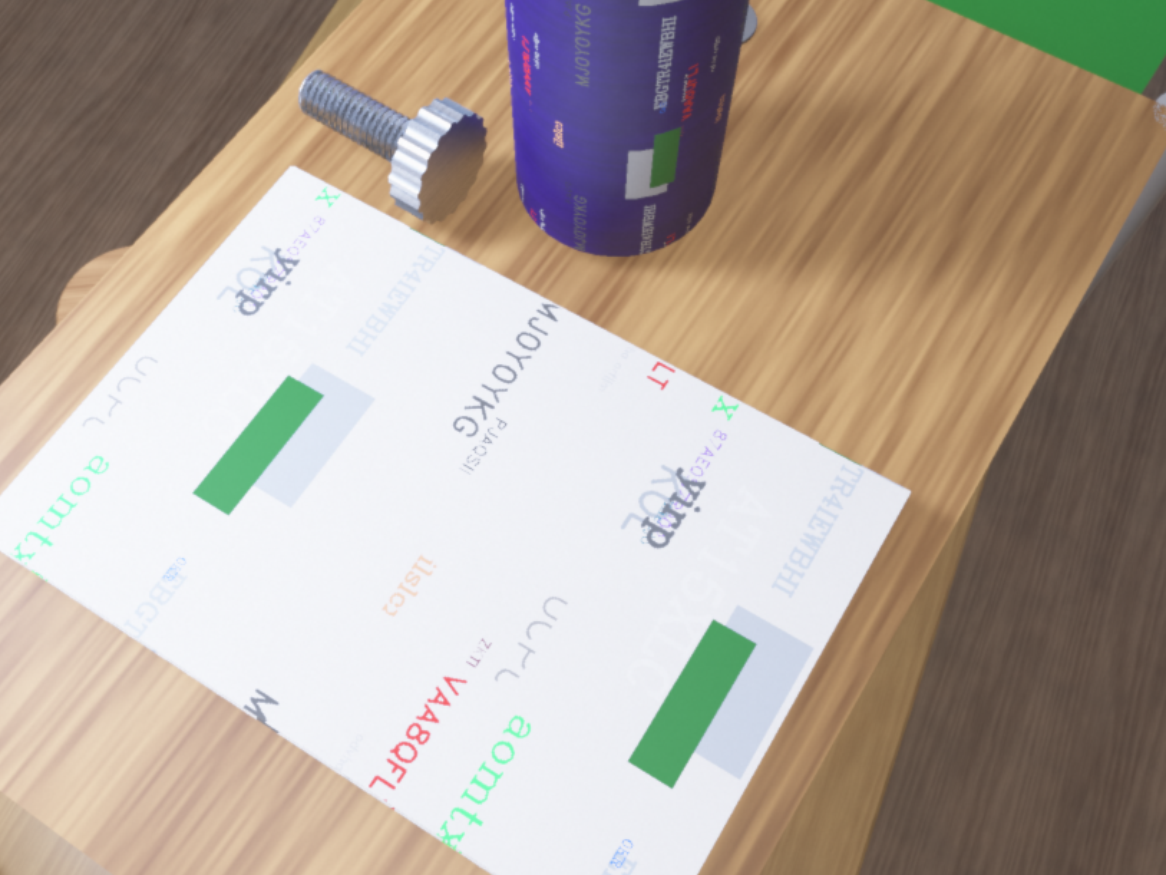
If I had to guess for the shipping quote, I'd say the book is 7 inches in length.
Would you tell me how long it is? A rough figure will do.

Approximately 9 inches.

